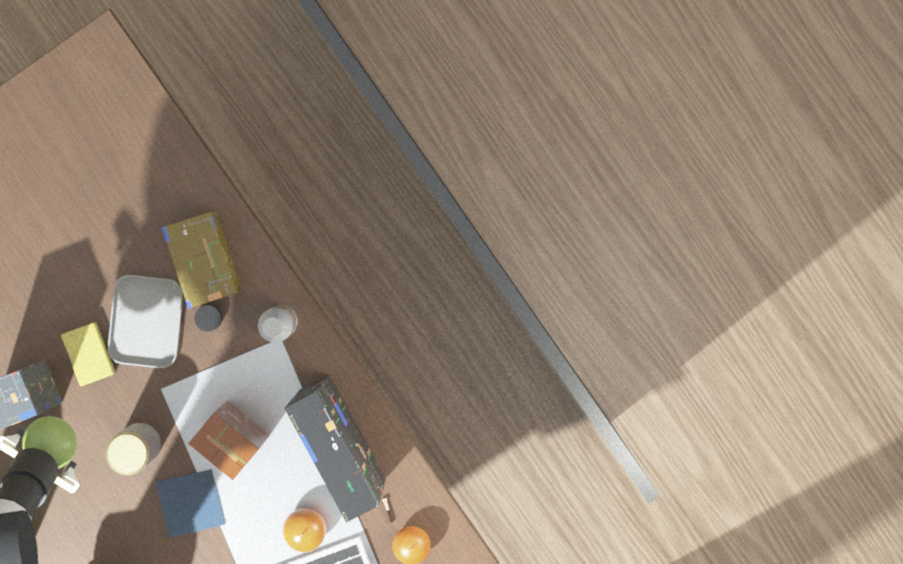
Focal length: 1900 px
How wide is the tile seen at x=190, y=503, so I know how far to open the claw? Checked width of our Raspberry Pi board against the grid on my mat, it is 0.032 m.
0.09 m.

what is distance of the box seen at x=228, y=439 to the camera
2.83 m.

